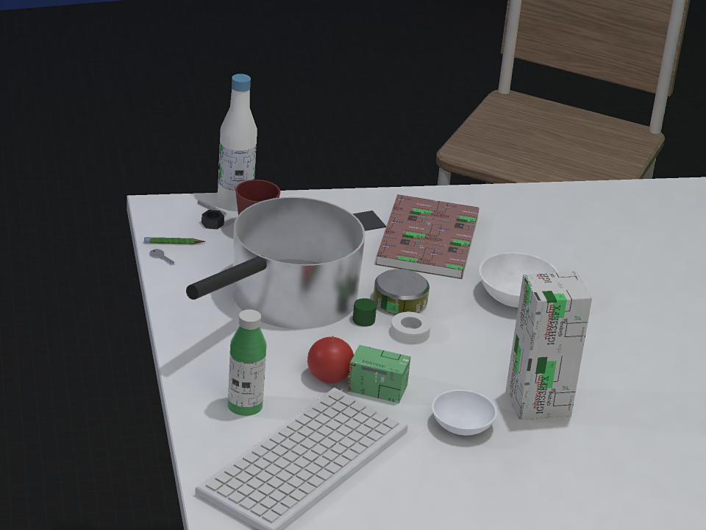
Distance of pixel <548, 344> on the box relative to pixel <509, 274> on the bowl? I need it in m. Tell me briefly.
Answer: It comes to 0.38 m.
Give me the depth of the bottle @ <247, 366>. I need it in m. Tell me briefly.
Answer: It's roughly 2.48 m from the lens.
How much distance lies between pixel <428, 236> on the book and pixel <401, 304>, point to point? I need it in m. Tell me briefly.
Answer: 0.22 m or so.
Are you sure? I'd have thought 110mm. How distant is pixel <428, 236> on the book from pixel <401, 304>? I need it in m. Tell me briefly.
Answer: About 0.22 m.
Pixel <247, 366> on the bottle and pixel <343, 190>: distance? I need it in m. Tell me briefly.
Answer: 0.67 m
